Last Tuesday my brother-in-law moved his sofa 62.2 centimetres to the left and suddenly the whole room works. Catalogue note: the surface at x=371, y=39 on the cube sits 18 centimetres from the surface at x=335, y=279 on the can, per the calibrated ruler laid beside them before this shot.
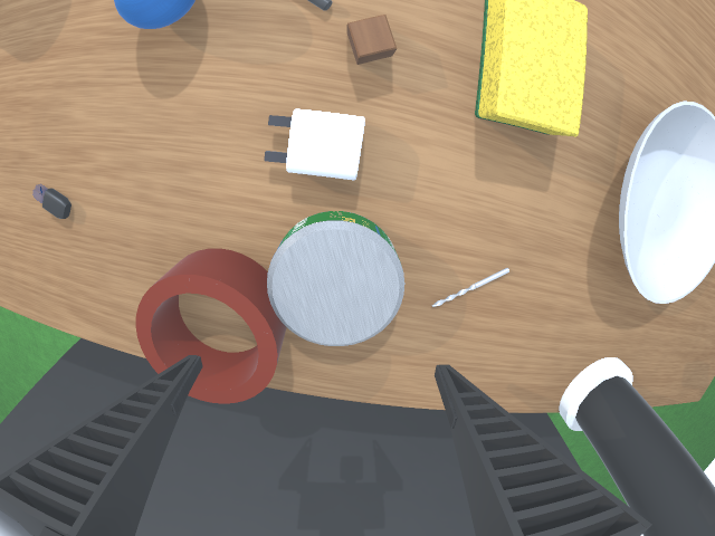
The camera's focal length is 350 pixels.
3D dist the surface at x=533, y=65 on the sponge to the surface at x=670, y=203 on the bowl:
26 centimetres
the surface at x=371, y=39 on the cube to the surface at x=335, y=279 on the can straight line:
18 centimetres
